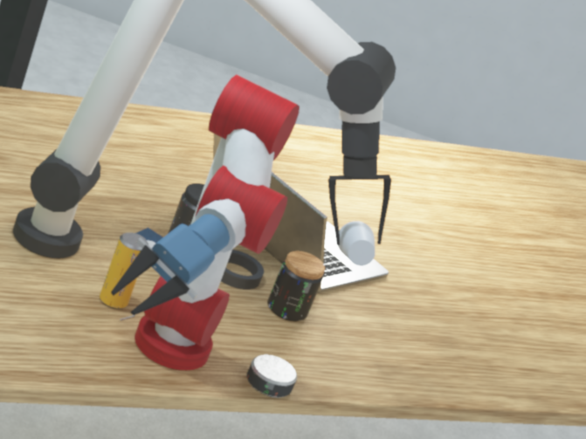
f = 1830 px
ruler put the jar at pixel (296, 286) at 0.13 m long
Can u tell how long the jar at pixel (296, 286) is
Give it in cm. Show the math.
Physical size = 13.0 cm (your figure)
Answer: 13.0 cm
